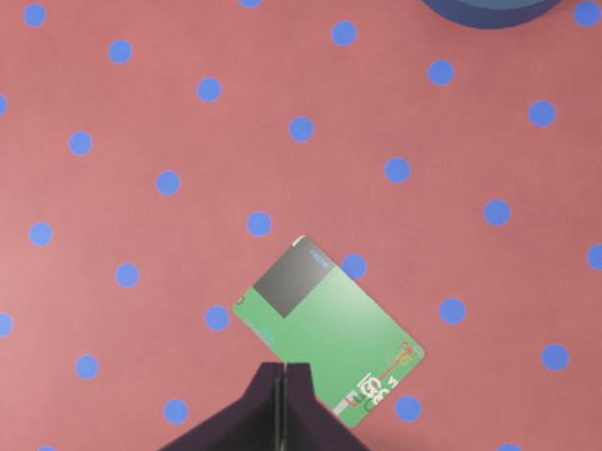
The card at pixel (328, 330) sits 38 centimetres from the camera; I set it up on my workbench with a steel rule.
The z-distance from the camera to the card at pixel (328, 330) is 38 centimetres.
